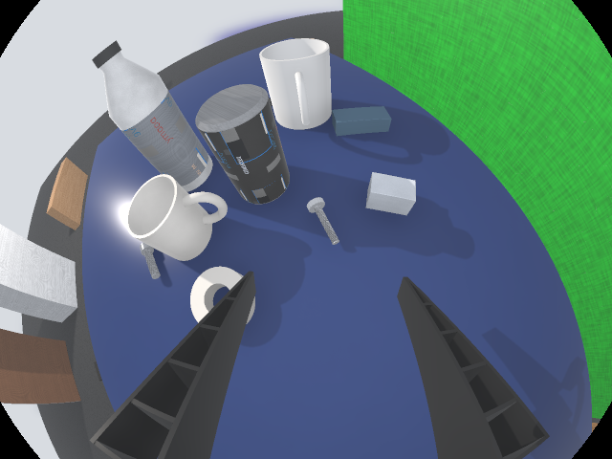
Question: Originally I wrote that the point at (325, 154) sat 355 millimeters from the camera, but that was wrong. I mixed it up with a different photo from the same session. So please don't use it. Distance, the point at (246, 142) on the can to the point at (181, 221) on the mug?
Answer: 99 millimeters

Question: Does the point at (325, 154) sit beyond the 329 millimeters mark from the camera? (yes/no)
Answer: no

